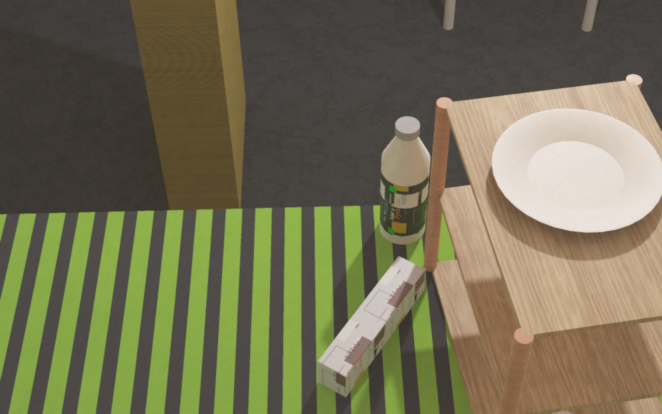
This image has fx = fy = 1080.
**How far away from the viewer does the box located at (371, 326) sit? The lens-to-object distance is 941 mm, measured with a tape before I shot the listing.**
941 mm

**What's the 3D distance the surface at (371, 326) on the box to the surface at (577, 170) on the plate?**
238 mm

